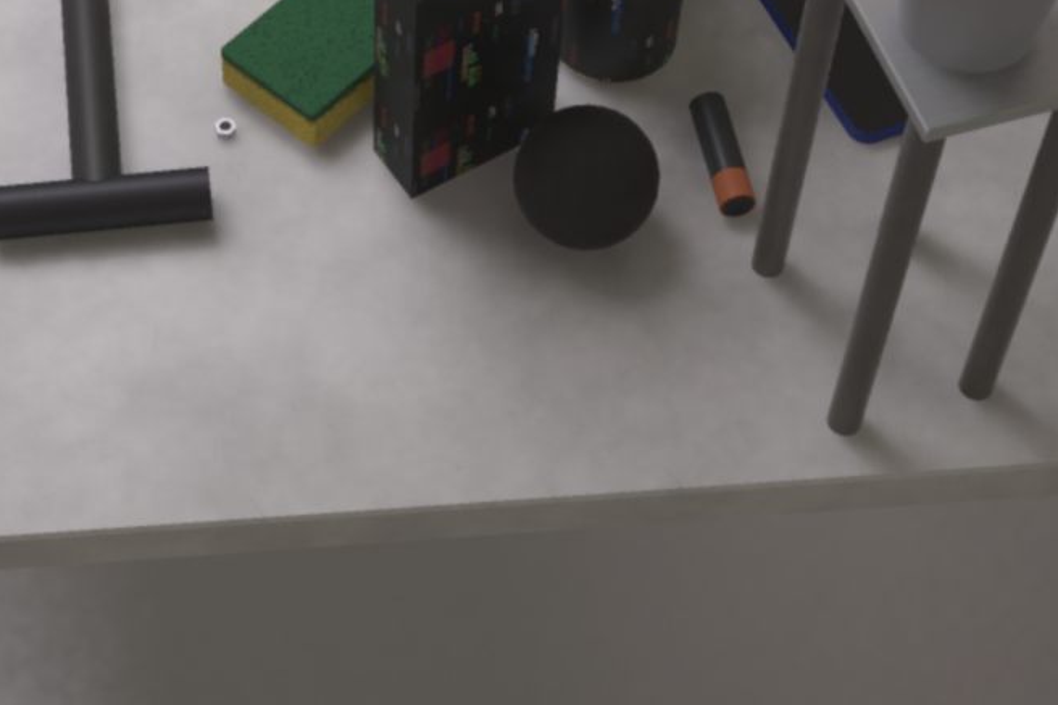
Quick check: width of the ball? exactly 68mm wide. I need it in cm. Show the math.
True size: about 6.8 cm (from the question)
There's nothing to calculate: the width is 6.8 cm.
